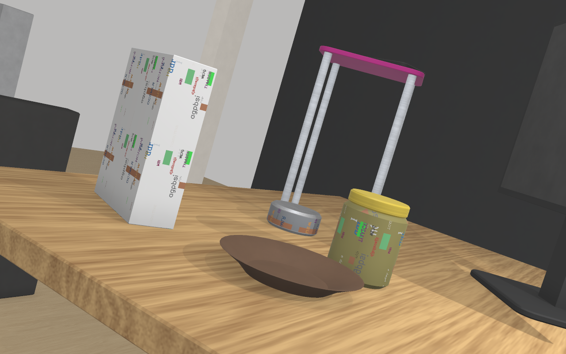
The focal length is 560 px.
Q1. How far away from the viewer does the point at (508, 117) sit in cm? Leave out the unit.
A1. 349.9

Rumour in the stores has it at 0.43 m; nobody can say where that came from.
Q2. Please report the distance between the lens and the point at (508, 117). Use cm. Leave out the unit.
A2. 349.9

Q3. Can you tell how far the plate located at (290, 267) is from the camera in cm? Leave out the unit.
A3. 64.4

